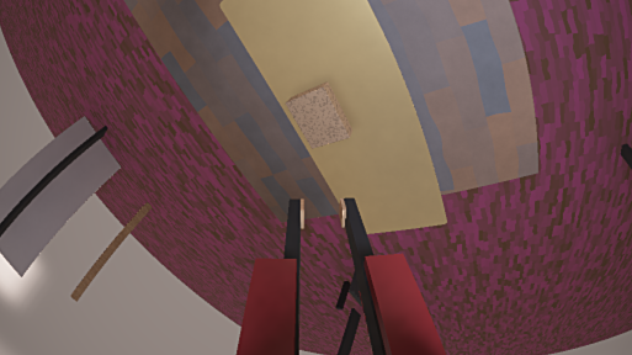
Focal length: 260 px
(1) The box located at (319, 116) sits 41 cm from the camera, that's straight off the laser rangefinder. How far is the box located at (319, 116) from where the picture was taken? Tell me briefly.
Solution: The stated value is 41 cm.
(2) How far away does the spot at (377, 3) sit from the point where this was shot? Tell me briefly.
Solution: That's 29.5 cm.
